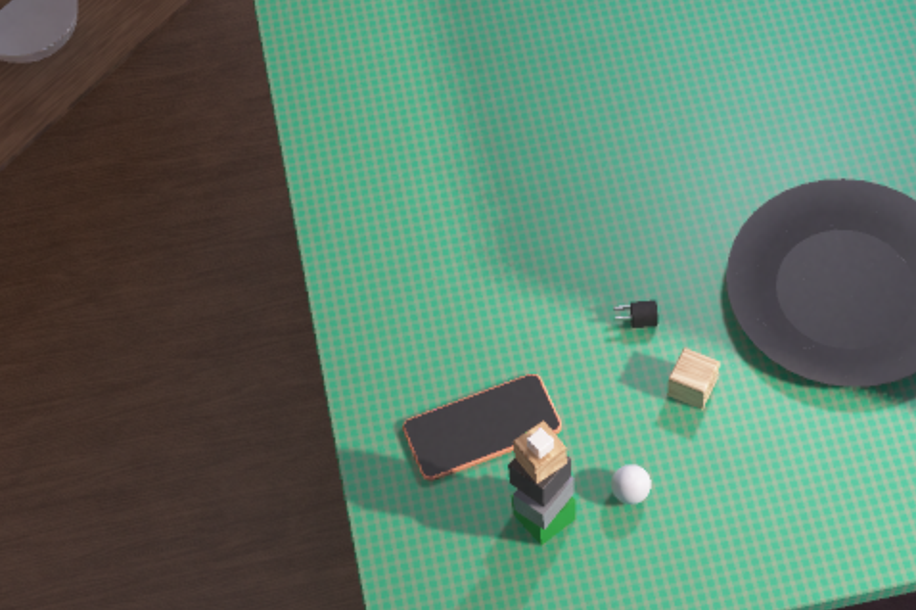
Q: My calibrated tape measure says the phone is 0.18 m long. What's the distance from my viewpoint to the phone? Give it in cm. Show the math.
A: Physical size: about 18.0 cm (from the question)
Endpoints: (412, 453), (550, 401)
Size in the image = sqrt((550 - 412)^2 + (453 - 401)^2) = 147 px
Focal length: about 1790 px
Distance from the camera = focal length * physical size / size in the image = 1790 * 18.0 / 147 = 219.2 cm
